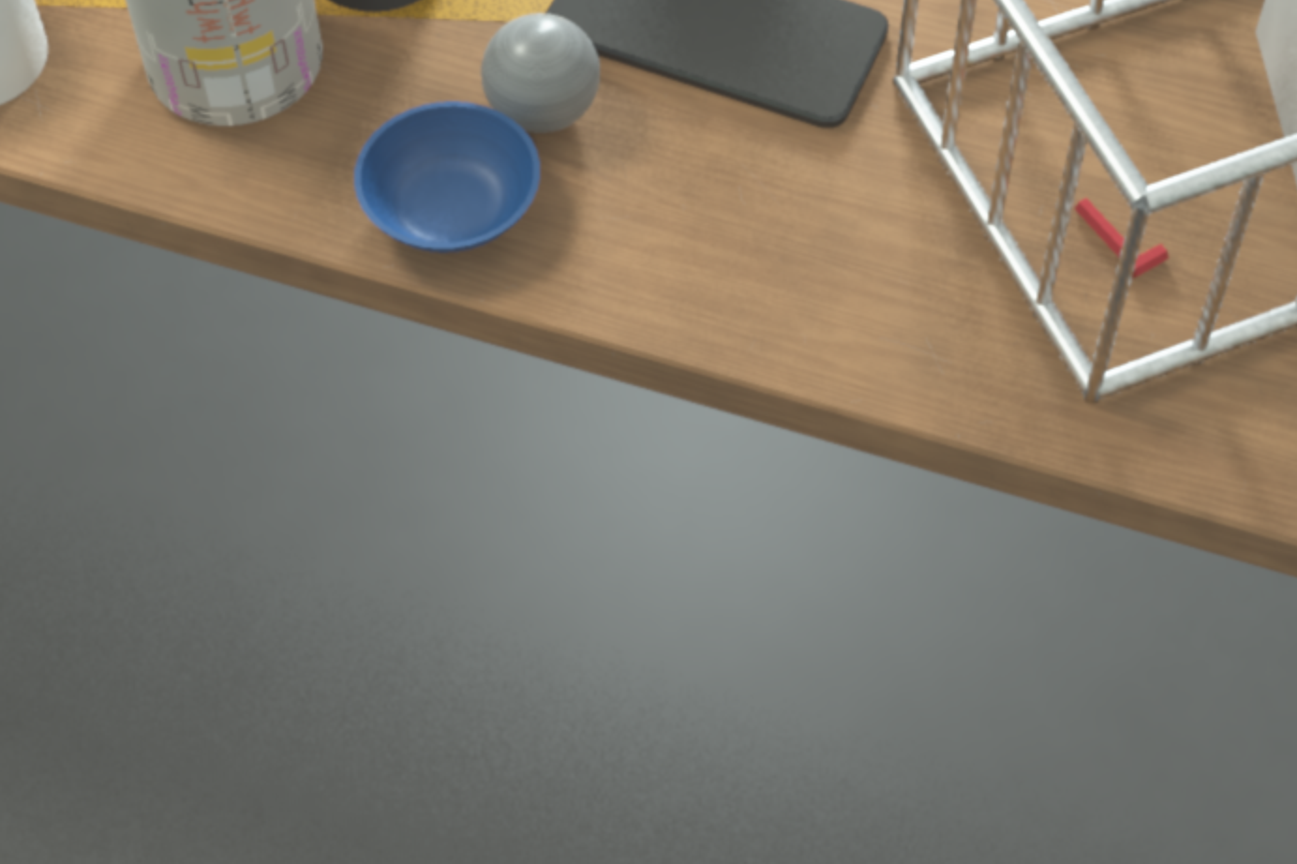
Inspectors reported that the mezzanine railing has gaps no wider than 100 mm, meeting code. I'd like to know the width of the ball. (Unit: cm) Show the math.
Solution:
Distance ≈ 111.0 cm
Edges: (491, 38), (590, 103)
Apparent size = √((590 - 491)² + (103 - 38)²) = 118 px
Focal length ≈ 2380 px
True size = distance × apparent size / focal length = 111.0 × 118 / 2380 = 5.5 cm
